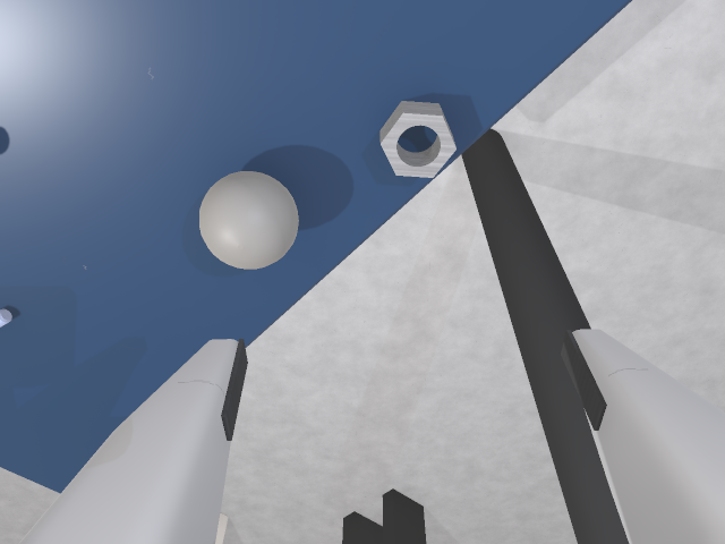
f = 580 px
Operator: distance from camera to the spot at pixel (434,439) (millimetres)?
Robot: Close to 1750 millimetres.
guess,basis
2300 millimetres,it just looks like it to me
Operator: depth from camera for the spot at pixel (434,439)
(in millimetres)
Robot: About 1750 millimetres from the camera.
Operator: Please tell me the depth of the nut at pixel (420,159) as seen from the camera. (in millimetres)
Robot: That's 233 millimetres.
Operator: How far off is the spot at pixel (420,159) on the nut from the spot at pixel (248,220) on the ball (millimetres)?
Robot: 73 millimetres
